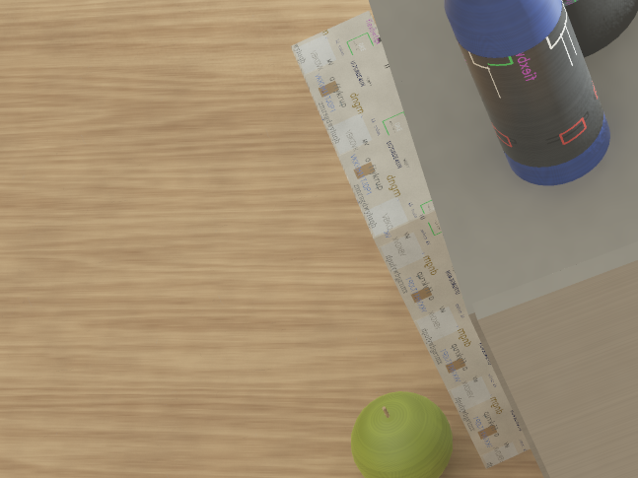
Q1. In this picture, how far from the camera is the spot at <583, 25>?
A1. About 4.9 ft

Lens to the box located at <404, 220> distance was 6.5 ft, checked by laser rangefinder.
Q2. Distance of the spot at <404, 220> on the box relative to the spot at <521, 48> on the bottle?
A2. About 1.6 ft

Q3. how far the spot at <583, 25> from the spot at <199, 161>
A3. About 3 ft

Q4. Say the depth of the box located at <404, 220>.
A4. 6.5 ft

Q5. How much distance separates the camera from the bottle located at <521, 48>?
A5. About 4.9 ft

